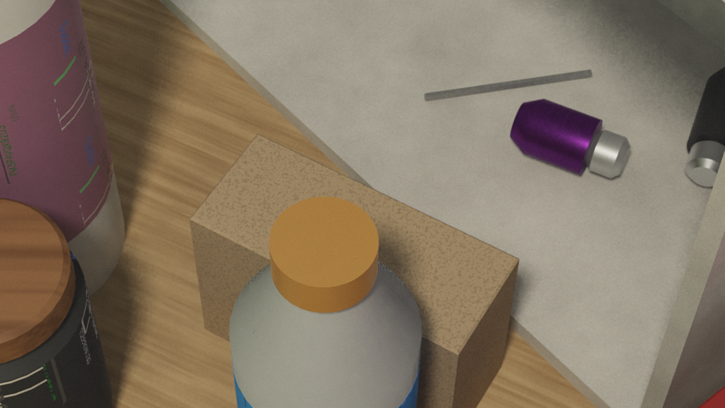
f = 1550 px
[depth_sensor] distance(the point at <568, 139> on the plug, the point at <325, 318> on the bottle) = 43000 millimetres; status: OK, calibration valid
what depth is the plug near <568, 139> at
599 millimetres
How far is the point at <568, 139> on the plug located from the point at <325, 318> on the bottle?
43000 millimetres can't be right. It looks like about 200 millimetres.
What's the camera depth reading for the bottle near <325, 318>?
429 millimetres
